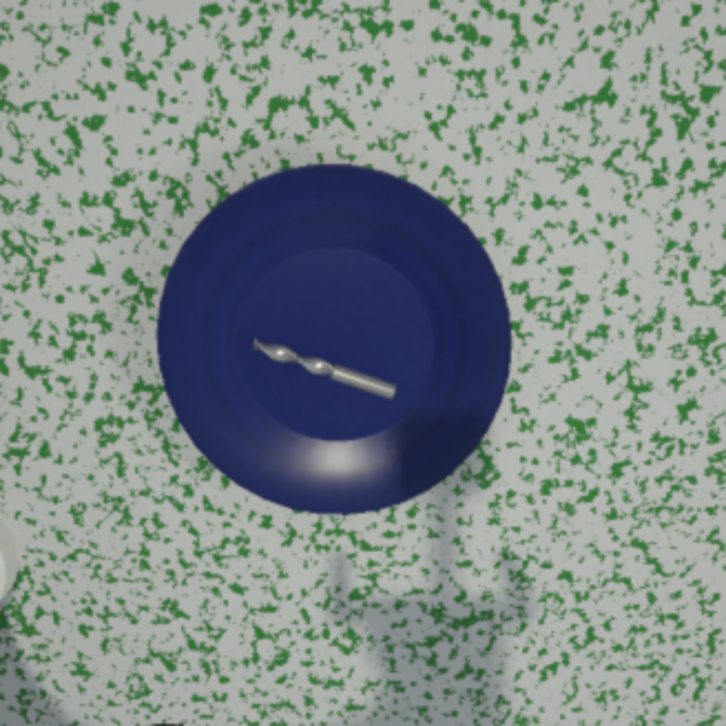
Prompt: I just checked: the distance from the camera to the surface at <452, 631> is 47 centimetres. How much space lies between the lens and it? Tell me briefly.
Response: The depth is 47 centimetres.

